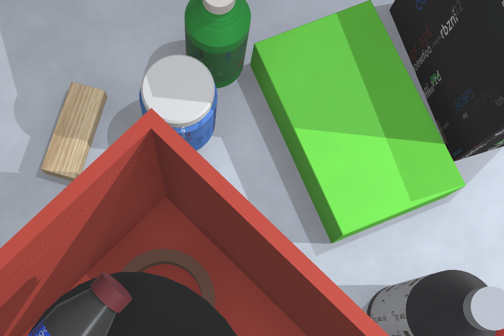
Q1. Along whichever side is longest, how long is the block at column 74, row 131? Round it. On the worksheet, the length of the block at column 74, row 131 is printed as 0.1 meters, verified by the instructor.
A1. 0.1 meters

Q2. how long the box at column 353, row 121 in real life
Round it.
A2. about 0.21 meters

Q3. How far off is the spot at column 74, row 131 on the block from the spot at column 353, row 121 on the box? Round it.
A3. about 0.28 meters

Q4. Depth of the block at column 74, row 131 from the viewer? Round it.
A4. about 0.64 meters

